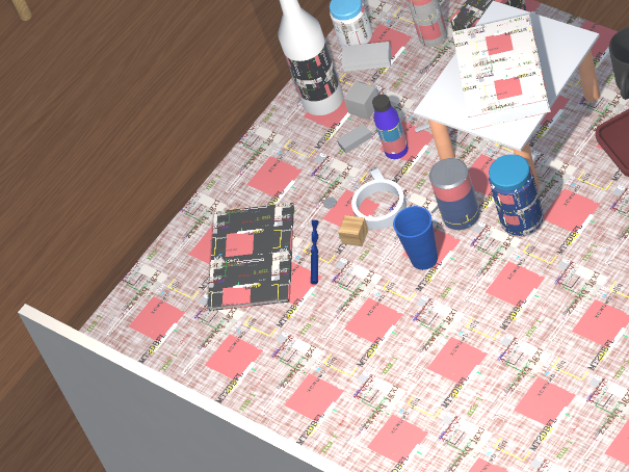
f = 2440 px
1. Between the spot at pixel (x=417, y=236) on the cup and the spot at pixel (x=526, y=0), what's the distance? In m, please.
0.63
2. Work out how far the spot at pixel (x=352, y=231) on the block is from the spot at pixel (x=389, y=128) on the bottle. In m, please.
0.2
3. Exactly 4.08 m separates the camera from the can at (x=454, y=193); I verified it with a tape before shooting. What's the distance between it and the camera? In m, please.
4.08
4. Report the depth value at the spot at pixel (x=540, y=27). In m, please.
4.2
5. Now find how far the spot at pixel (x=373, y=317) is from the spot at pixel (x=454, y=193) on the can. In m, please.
0.25
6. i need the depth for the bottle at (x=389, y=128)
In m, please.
4.22
